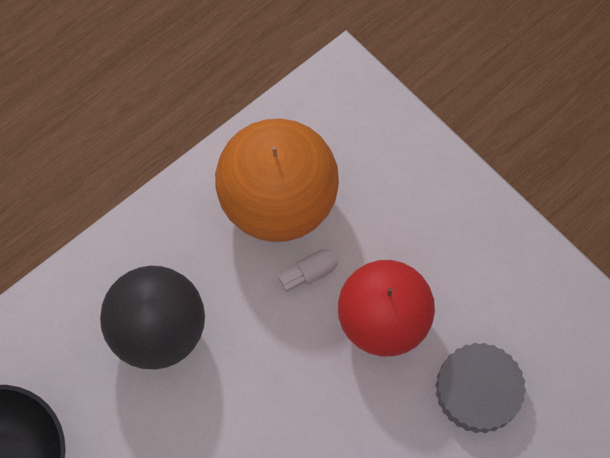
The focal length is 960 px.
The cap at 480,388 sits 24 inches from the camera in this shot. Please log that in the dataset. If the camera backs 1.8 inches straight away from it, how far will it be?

25.8 inches

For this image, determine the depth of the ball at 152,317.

22.7 inches

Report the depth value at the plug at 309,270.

25.2 inches

